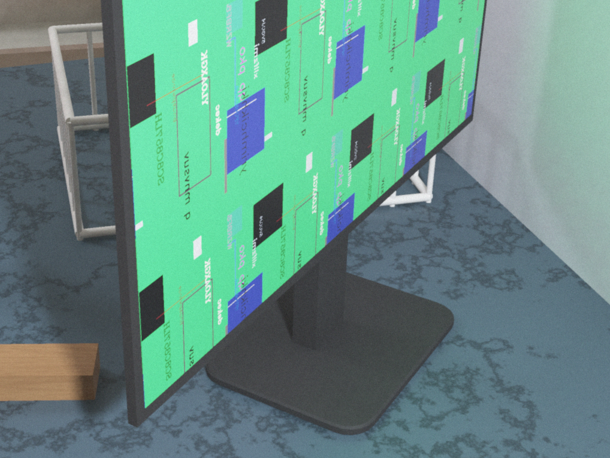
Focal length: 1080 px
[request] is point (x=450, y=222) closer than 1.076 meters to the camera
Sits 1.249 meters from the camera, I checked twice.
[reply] No.
